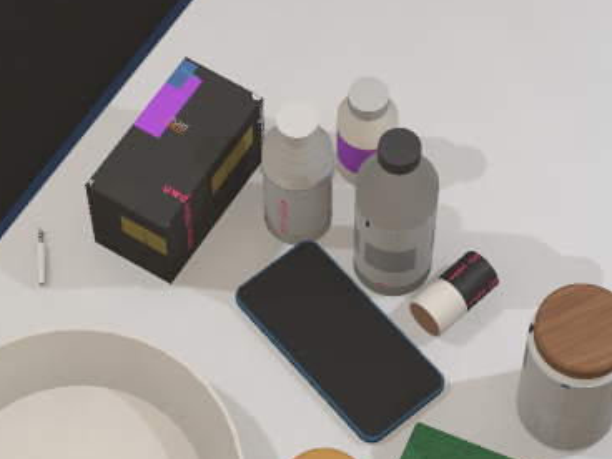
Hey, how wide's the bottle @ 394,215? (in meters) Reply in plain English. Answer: It measures about 0.06 m.
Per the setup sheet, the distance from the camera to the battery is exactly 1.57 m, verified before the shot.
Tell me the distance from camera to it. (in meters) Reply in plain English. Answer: The answer is 1.57 m.
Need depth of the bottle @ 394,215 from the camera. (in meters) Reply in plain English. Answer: The camera is 1.5 m from the bottle @ 394,215.
